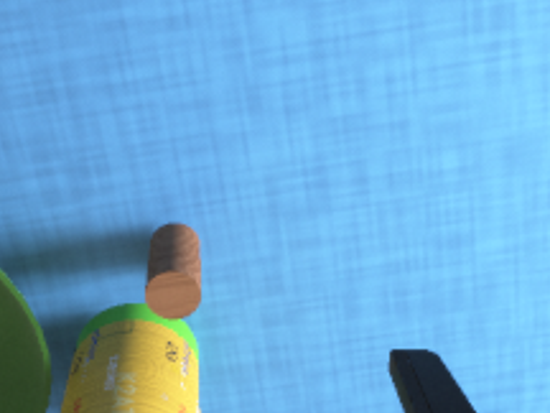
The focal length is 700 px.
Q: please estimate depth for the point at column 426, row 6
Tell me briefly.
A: About 32.9 centimetres.
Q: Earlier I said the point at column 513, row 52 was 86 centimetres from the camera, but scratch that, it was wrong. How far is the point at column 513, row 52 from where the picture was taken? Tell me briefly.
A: Maybe 34.5 centimetres.
